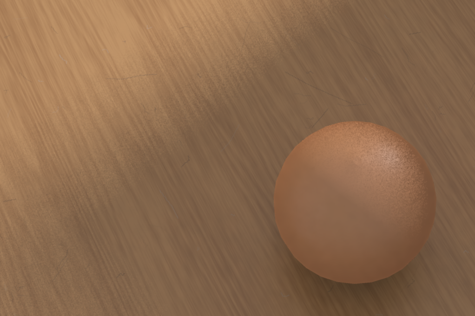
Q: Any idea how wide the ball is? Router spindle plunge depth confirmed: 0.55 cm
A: ~5.5 cm.
